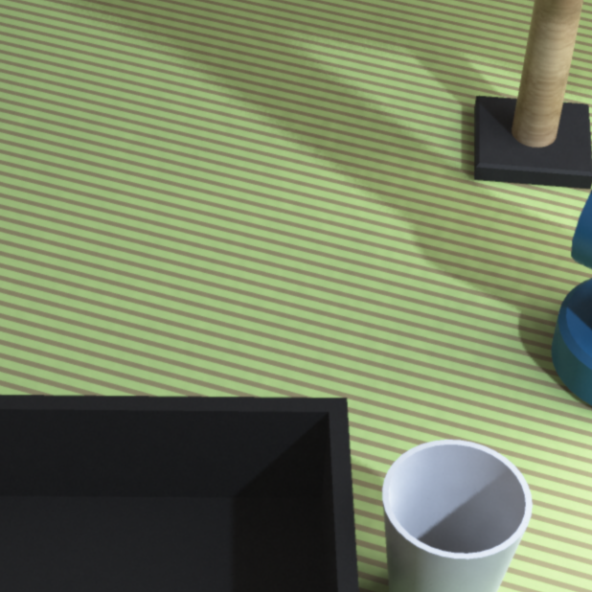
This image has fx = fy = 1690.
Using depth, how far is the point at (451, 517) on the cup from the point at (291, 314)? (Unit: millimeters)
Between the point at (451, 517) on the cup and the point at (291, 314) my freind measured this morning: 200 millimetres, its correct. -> 200 millimetres
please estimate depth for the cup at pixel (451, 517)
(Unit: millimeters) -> 866 millimetres
